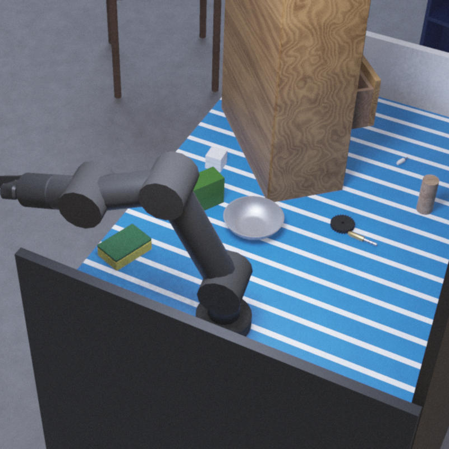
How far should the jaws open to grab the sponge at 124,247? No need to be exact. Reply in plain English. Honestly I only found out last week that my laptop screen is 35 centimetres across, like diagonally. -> Approximately 7 centimetres.
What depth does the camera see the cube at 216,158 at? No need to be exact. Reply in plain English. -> 222 centimetres, roughly.
